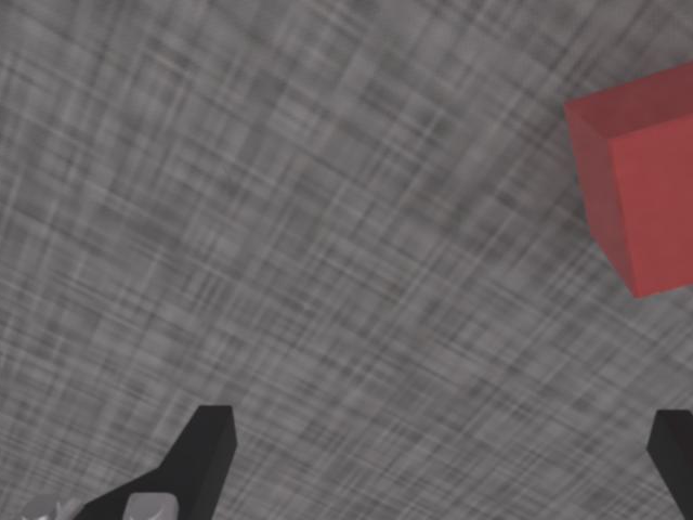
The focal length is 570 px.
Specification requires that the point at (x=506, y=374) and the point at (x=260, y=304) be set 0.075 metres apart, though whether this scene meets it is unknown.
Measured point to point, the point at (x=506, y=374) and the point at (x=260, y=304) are 0.065 metres apart.
